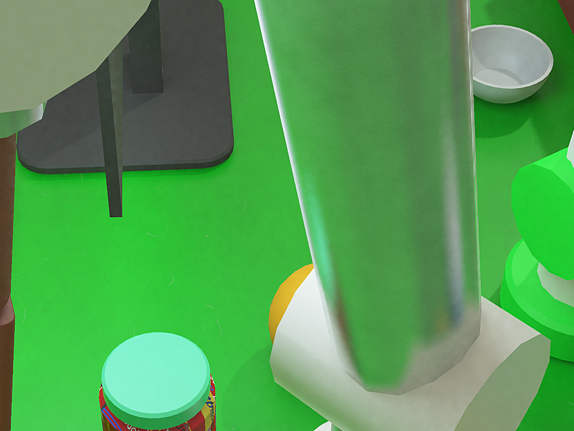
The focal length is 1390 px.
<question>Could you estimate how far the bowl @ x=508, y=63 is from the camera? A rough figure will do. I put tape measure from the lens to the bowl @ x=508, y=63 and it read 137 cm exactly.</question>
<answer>137 cm.</answer>
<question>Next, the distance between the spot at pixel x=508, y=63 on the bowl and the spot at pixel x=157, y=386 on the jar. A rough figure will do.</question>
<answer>59 cm.</answer>
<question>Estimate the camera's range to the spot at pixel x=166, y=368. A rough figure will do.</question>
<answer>95 cm.</answer>
